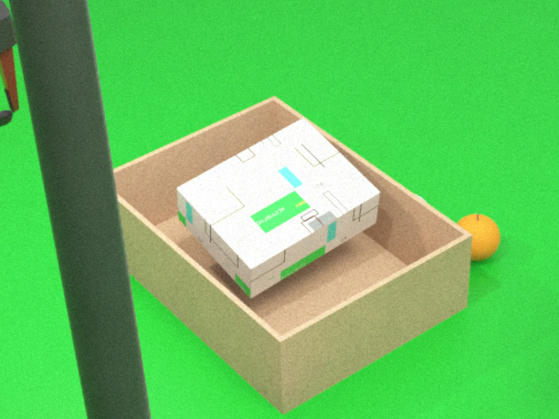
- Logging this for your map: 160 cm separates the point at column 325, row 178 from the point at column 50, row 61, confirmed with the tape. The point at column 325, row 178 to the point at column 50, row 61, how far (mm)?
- 1600 millimeters
